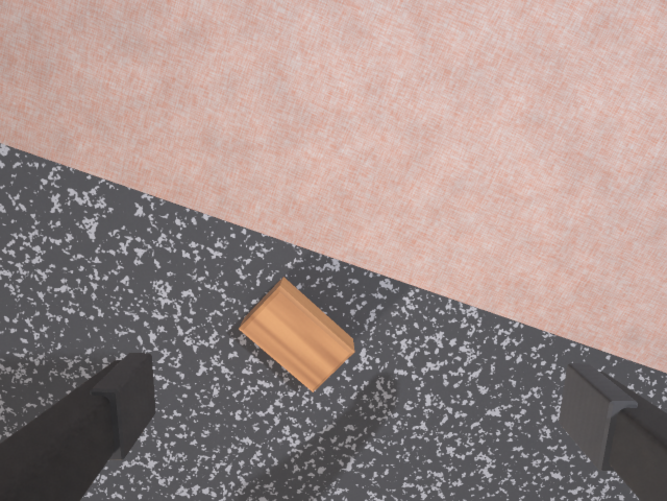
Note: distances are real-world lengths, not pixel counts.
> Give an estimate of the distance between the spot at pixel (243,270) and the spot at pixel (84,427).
93 millimetres
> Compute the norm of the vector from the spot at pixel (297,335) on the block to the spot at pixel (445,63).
698 millimetres
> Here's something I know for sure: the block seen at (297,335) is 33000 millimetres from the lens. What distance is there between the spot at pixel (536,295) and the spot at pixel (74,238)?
818 millimetres
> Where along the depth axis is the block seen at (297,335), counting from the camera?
That 33000 millimetres doesn't fit this picture. I'd estimate 158 millimetres.
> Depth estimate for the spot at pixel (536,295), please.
818 millimetres
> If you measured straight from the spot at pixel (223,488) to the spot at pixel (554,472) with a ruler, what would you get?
145 millimetres
